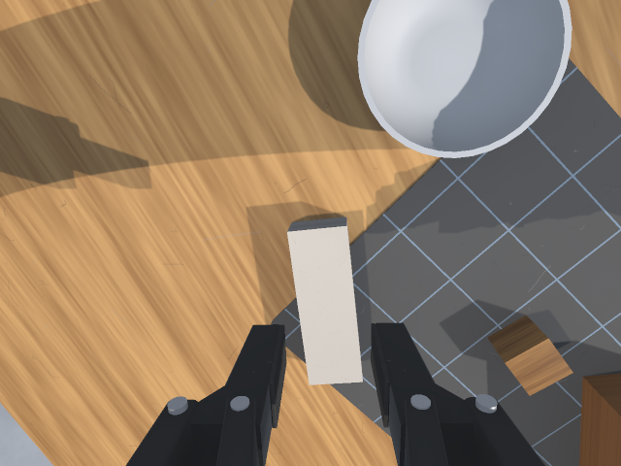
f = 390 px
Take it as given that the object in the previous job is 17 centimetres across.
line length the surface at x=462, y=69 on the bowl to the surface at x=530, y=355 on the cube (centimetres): 16
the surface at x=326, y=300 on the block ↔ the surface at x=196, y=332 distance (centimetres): 10
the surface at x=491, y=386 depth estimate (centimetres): 25
